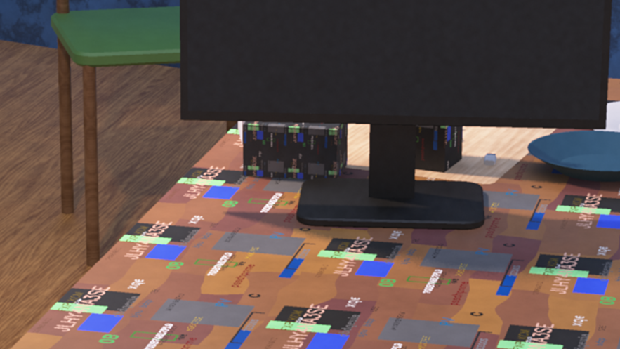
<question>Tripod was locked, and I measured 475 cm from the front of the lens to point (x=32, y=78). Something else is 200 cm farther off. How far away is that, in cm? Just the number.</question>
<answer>675</answer>
